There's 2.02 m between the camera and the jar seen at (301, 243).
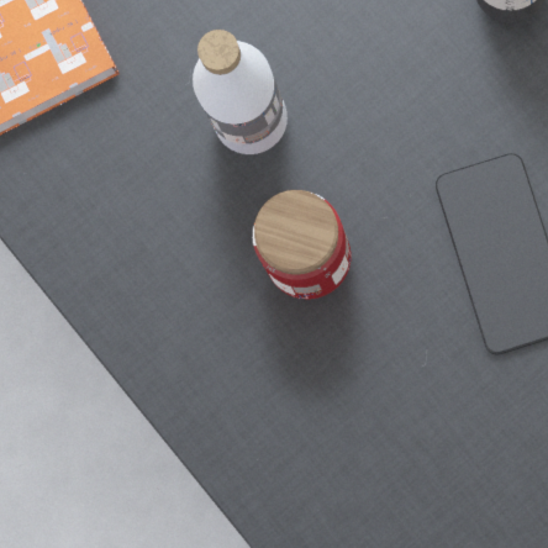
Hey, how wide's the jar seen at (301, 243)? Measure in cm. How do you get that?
Depth = 202.0 cm (as stated)
Edge pixels: (263, 263), (341, 224)
Apparent size = √((341 - 263)² + (263 - 224)²) = 87 px
Focal length ≈ 2670 px
Actual size = depth · apparent size / focal length = 202.0 · 87 / 2670 = 6.6 cm
